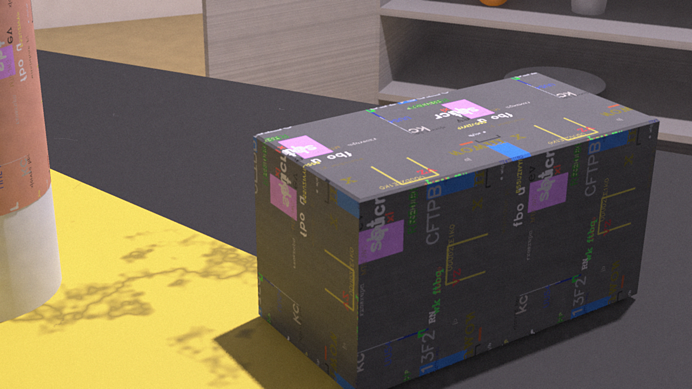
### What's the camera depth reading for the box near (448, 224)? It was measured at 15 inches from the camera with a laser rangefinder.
15 inches

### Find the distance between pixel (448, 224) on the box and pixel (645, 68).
~84.6 inches

